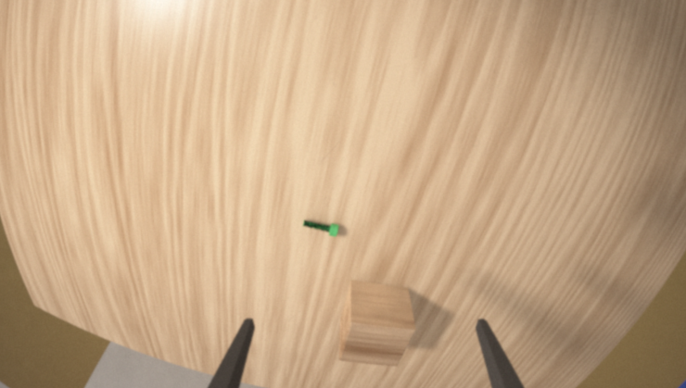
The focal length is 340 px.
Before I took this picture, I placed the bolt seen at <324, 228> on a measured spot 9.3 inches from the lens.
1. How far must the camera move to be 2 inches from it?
7.3 inches.
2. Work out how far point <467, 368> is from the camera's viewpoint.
About 12.7 inches.
